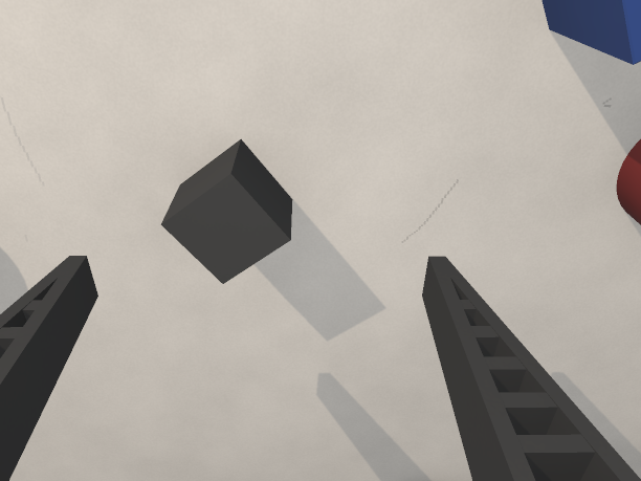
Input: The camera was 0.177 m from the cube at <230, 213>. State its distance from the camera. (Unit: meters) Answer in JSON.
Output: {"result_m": 0.177}
